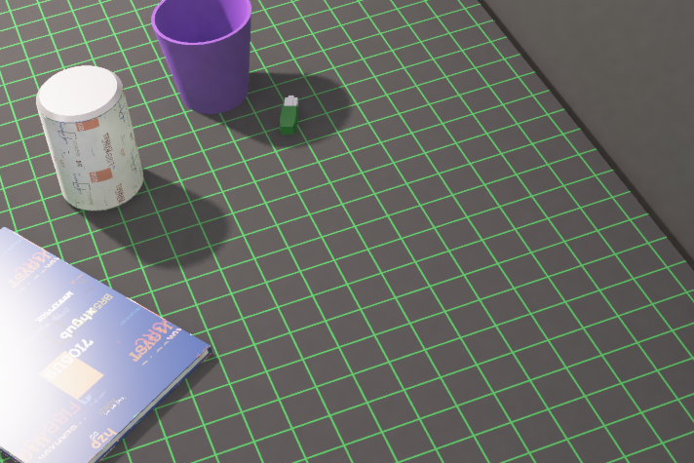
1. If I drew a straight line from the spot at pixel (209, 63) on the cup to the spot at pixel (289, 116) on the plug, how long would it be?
88 mm
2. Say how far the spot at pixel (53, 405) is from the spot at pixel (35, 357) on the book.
54 mm
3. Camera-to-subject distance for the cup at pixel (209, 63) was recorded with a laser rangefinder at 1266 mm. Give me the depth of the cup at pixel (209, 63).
1266 mm
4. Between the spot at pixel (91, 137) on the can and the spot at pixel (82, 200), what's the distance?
74 mm
